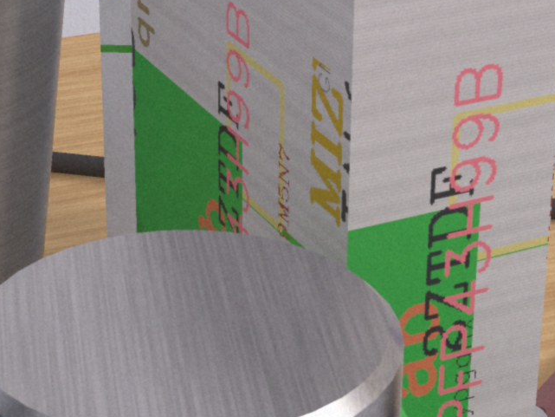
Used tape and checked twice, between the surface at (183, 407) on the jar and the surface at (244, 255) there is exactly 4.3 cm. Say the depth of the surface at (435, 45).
31.4 cm

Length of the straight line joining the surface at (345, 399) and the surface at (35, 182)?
21.2 cm

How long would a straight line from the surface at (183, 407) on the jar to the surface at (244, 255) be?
4.3 cm

